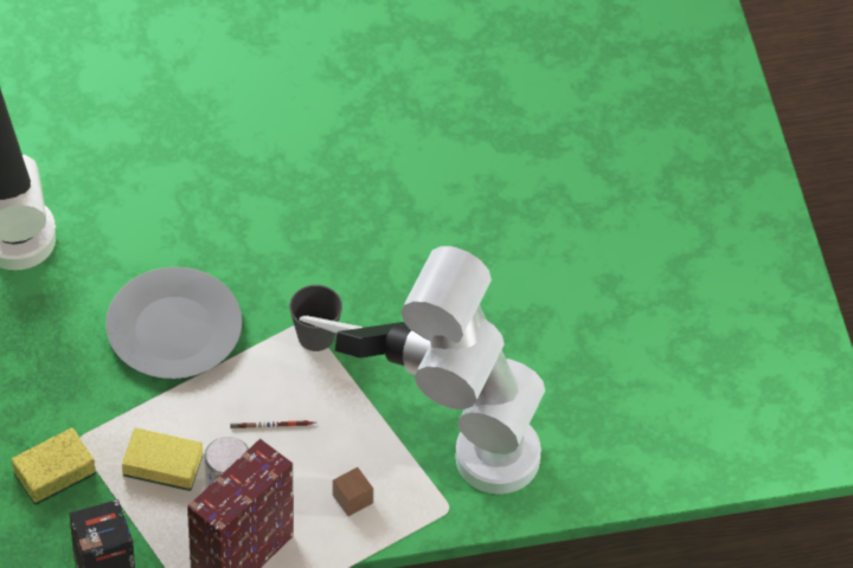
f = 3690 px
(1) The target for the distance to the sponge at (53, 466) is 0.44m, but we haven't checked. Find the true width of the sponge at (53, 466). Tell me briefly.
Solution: I'd say 0.07m.
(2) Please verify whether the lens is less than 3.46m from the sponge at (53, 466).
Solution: no
